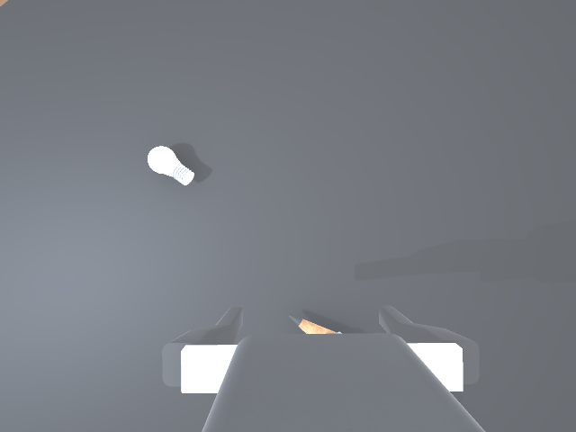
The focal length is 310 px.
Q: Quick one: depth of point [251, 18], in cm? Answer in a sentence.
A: Along the camera's viewing axis, point [251, 18] is 23.5 cm out.
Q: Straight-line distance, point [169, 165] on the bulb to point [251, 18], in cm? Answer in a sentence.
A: In the real scene, point [169, 165] on the bulb and point [251, 18] are separated by 12.8 cm, point to point.
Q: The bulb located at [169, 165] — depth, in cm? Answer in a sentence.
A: Seen from the camera, the bulb located at [169, 165] lies at a depth of 22.2 cm.
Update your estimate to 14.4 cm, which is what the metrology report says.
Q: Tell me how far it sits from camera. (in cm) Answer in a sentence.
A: Relative to the camera, the bulb located at [169, 165] sits at a depth of 14.4 cm.
